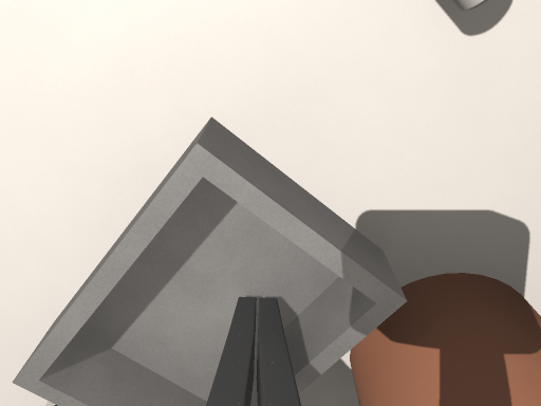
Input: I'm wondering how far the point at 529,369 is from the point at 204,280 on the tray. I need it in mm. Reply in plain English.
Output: The distance is about 103 mm.
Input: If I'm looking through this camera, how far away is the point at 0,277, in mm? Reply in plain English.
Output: It's about 157 mm away.
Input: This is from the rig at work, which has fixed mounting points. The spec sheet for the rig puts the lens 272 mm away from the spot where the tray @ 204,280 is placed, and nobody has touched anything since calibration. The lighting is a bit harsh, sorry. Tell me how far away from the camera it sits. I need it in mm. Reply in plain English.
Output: The depth is 272 mm.
